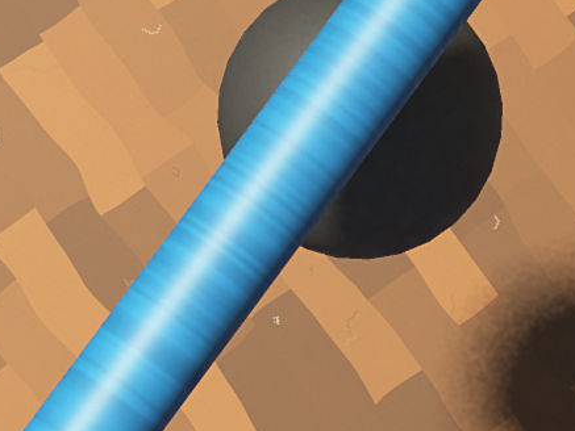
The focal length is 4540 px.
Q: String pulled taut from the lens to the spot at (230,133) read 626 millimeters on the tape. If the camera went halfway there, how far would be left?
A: 313 millimeters
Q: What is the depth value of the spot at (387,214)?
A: 620 millimeters
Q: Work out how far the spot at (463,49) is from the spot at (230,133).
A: 34 millimeters
